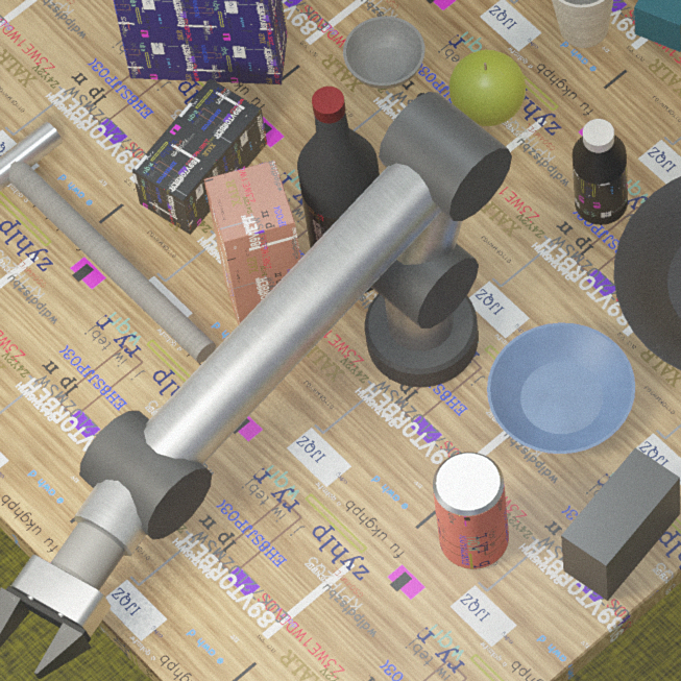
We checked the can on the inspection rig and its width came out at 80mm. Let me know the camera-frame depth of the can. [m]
roughly 4.91 metres

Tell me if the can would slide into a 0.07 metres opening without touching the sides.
no

